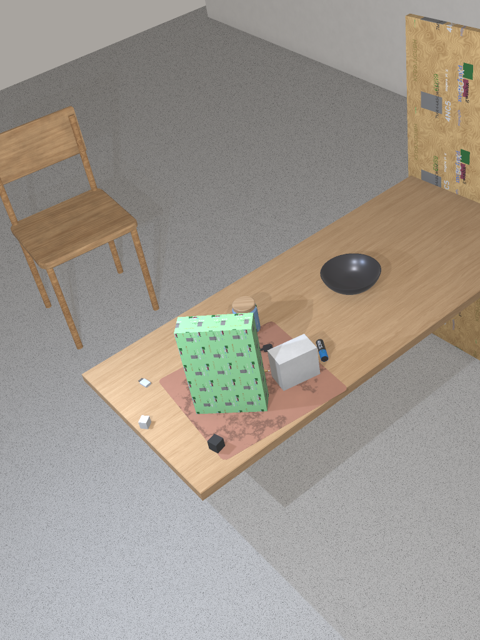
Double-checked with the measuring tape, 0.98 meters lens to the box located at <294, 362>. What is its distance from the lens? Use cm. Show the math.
Depth ≈ 98.0 cm (your figure)
Answer: 98.0 cm
